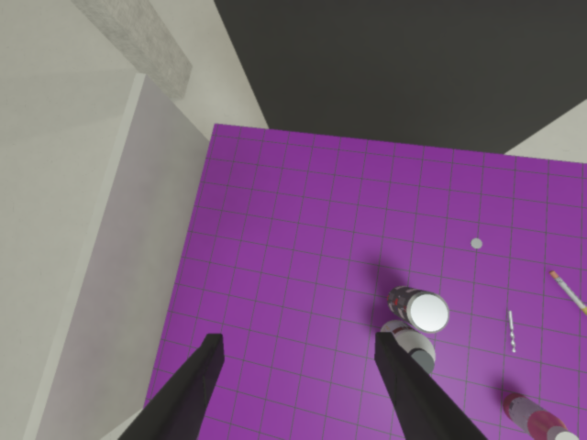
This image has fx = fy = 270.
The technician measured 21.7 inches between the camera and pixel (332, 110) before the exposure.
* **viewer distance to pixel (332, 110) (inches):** 21.7
